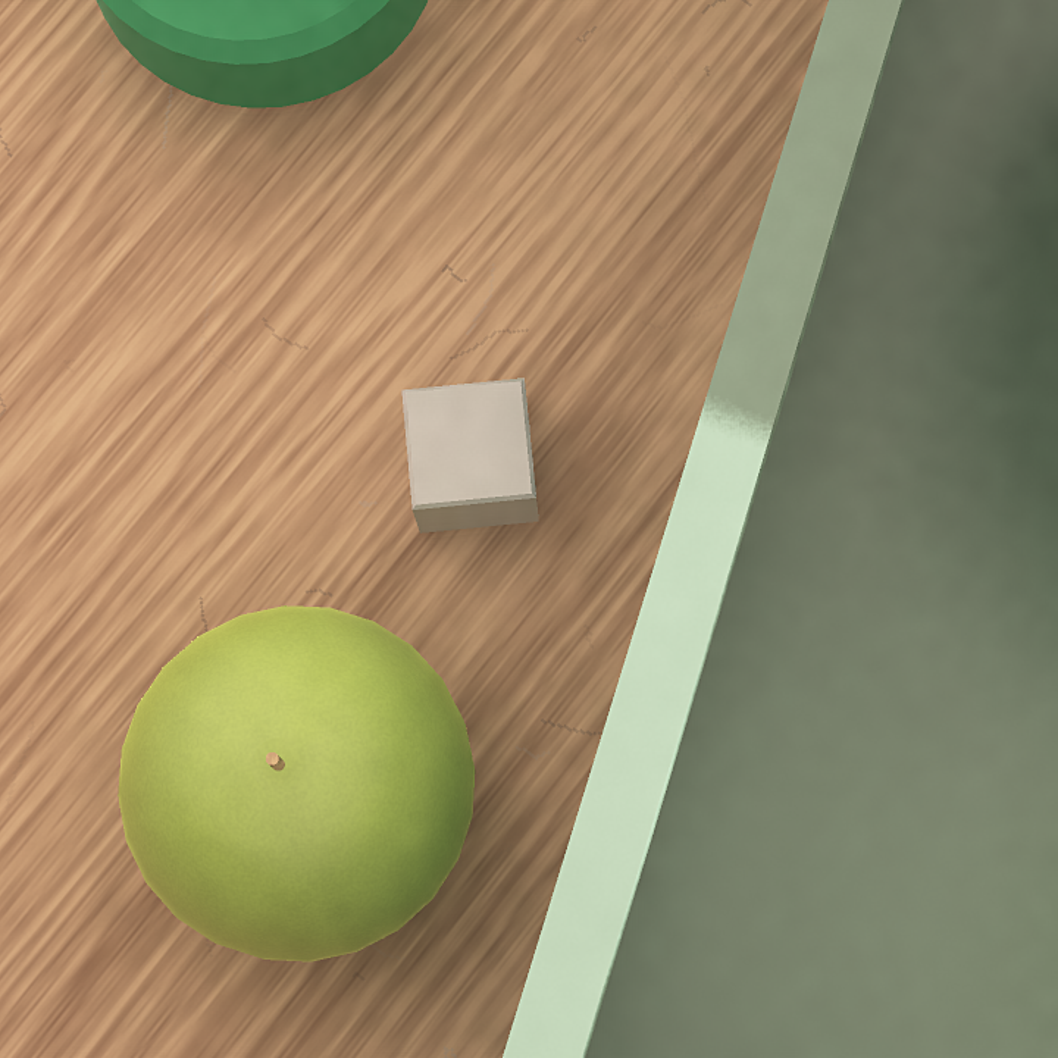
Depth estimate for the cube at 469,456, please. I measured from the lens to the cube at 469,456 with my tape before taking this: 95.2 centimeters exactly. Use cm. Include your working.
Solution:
Distance from the camera = 95.2 cm (given)
Answer: 95.2 cm
